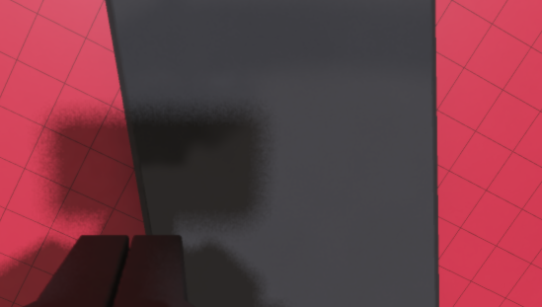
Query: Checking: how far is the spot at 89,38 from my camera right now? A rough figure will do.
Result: 0.14 m
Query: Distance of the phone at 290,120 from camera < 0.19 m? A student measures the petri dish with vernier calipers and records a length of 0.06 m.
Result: Yep
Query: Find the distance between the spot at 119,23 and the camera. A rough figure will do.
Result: 0.13 m
